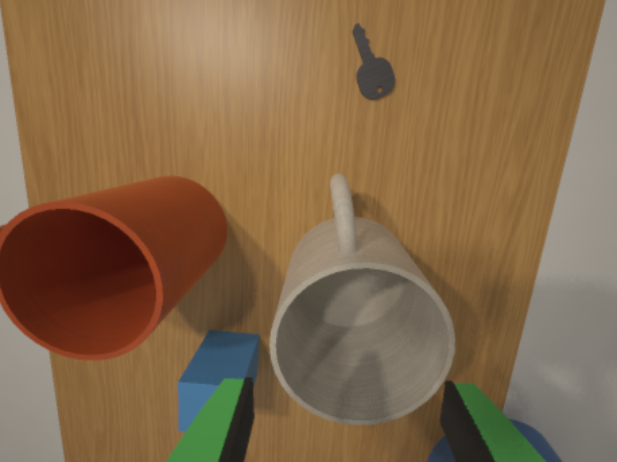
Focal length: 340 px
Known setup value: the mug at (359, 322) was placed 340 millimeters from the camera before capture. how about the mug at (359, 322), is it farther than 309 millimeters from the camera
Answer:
Yes.
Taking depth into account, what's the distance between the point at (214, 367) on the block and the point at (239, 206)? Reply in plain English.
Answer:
I get 144 millimeters.
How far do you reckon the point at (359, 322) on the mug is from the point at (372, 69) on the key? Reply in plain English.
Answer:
It comes to 235 millimeters.
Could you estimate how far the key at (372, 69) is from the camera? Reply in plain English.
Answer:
The depth is 279 millimeters.
